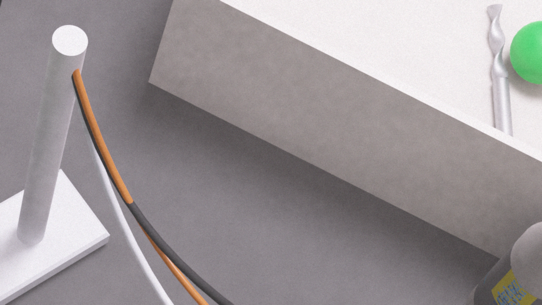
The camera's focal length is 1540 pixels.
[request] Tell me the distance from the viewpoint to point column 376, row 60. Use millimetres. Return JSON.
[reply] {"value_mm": 1027}
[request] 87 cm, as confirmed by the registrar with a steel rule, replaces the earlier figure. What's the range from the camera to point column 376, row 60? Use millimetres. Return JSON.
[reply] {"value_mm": 870}
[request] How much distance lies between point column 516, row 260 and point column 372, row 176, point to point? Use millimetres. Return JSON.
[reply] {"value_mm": 103}
